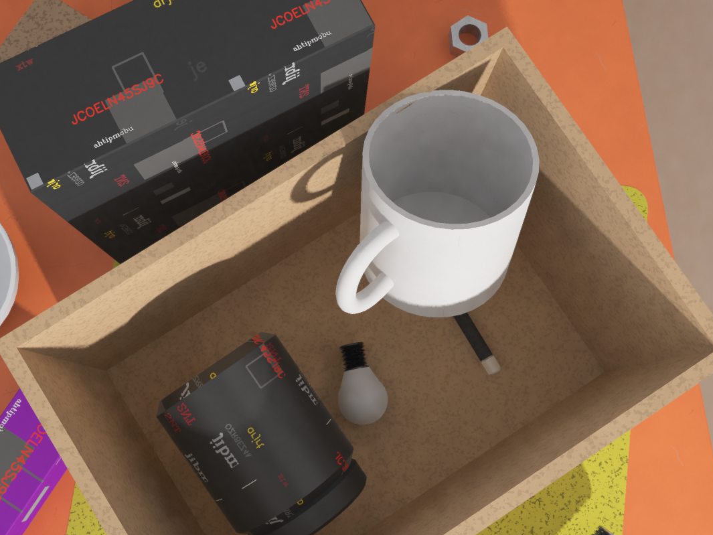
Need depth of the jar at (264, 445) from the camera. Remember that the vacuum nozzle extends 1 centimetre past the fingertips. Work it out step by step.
Physical span ≈ 7.8 cm
Edges: (206, 488), (325, 407)
Span in the image = √((325 − 206)² + (488 − 407)²) = 144 px
Focal length ≈ 840 px
Distance from the camera = focal length × physical span ÷ span in the image = 840 × 7.8 ÷ 144 = 45.5 cm
